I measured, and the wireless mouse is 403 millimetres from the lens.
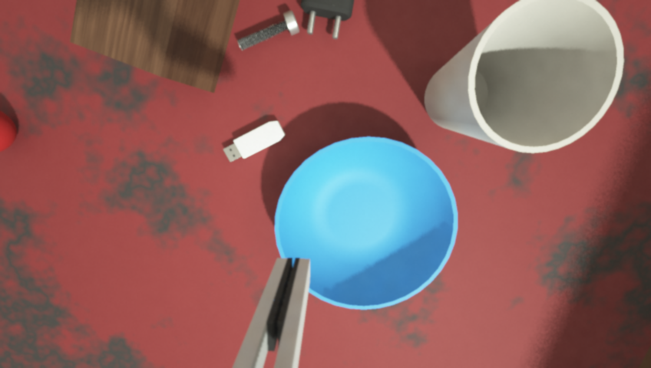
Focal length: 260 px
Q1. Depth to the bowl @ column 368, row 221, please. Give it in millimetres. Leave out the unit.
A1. 233

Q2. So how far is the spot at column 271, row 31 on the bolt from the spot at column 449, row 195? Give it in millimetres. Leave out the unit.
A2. 180

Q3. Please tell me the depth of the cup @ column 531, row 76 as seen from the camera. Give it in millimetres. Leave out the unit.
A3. 171

